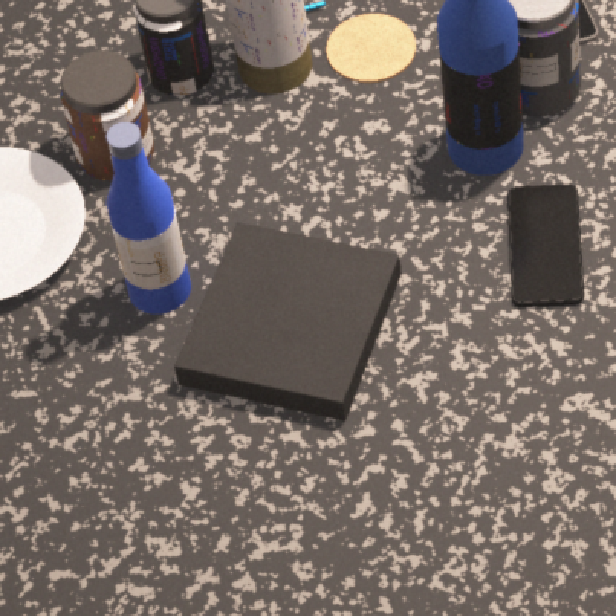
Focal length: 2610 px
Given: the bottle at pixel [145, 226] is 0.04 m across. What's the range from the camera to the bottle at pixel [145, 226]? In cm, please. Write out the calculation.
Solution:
Physical size = 4.0 cm, as given
Opposite edges: (111, 225), (173, 210)
Apparent size = sqrt((173 - 111)^2 + (225 - 210)^2) = 64 px
Distance = focal length * physical size / apparent size = 2610 * 4.0 / 64 = 163.1 cm
